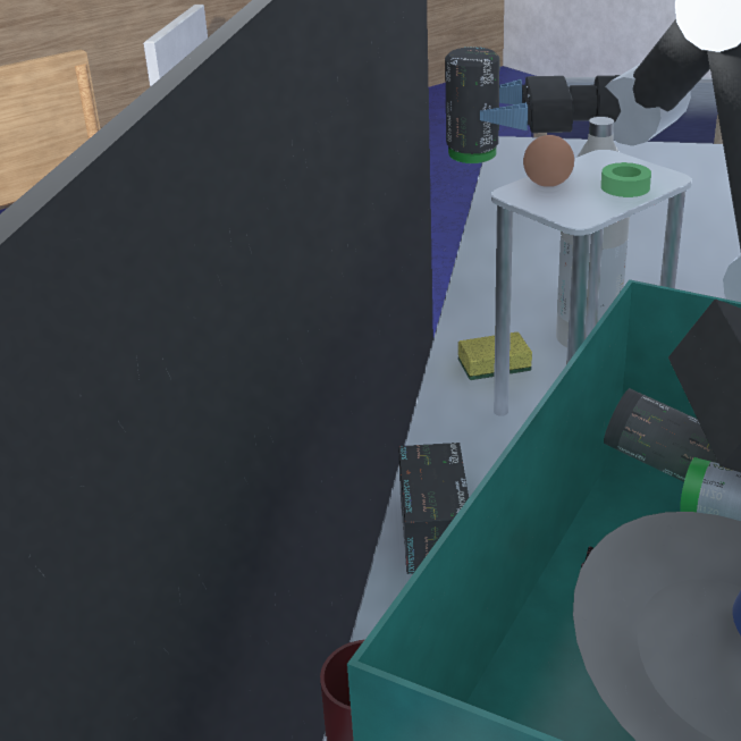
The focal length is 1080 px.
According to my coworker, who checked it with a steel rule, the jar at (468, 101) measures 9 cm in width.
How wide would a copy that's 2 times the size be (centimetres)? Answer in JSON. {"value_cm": 18}
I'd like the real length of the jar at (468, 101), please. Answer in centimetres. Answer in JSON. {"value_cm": 20}
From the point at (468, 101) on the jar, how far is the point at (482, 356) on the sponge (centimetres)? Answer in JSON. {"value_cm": 46}
